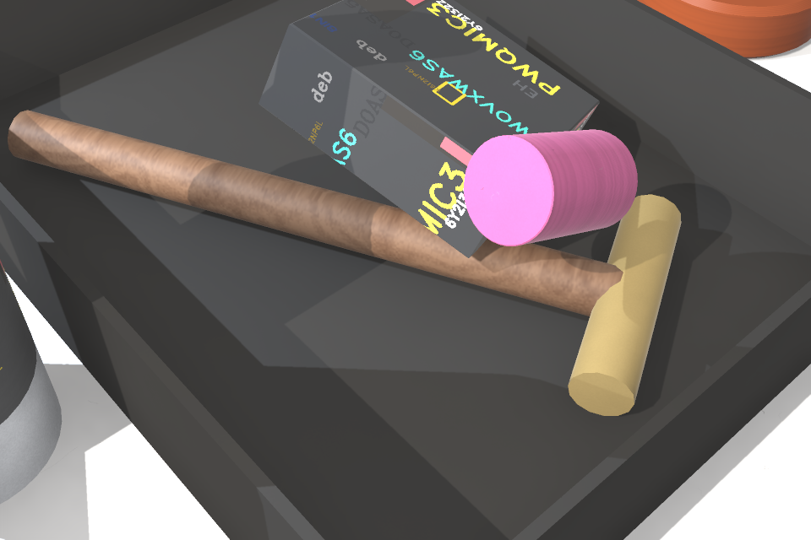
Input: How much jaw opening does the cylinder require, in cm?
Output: It measures about 3.9 cm.
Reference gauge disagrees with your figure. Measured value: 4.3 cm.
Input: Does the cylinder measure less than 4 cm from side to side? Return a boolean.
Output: false
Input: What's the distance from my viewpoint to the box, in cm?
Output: The camera is 46.1 cm from the box.
